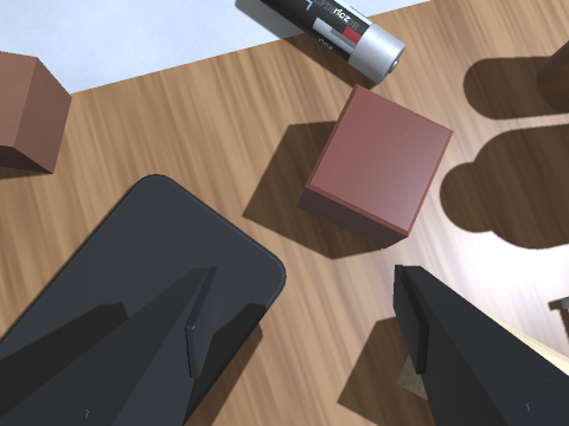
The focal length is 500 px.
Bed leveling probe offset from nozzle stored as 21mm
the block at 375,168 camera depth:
186mm.
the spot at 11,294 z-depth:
209mm.
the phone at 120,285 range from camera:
203mm.
